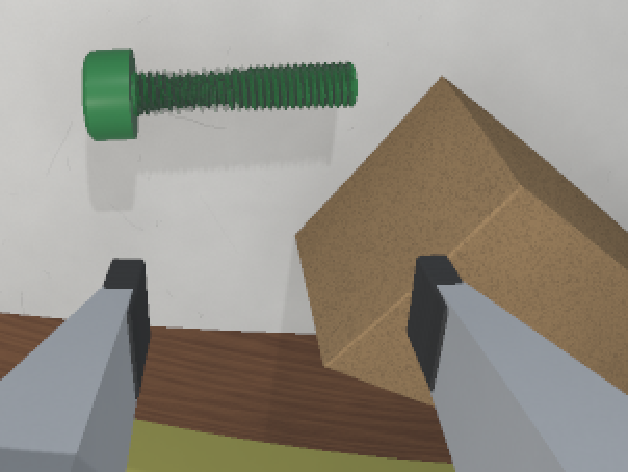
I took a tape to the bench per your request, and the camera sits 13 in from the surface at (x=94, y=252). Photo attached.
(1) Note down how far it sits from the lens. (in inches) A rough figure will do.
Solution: 13 in.
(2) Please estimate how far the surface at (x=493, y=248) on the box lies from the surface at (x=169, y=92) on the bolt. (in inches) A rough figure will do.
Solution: 6 in.
